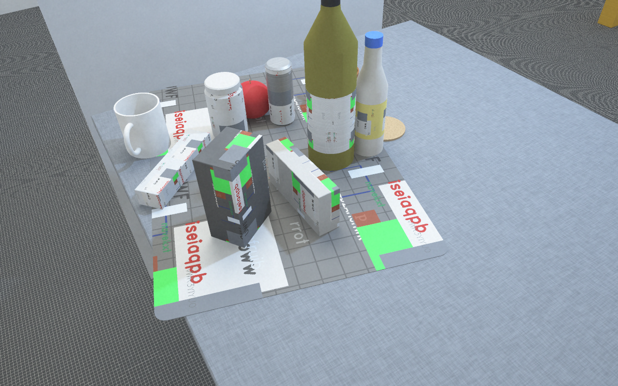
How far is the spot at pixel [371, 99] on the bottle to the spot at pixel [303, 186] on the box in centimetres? 21.4
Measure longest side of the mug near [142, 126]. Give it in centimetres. 13.1
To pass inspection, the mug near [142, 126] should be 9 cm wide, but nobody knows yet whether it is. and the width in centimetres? 8.4
